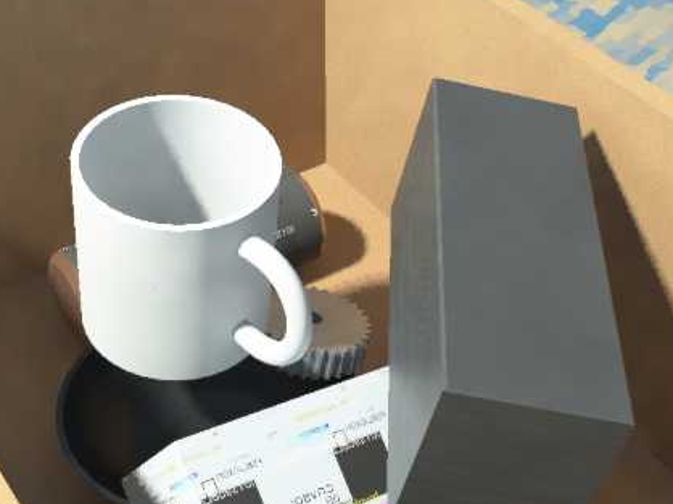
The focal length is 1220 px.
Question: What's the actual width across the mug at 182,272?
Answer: 0.079 m

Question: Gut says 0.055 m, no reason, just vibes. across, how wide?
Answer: 0.079 m

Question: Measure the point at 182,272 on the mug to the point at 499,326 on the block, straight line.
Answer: 0.135 m

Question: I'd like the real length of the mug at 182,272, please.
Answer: 0.116 m

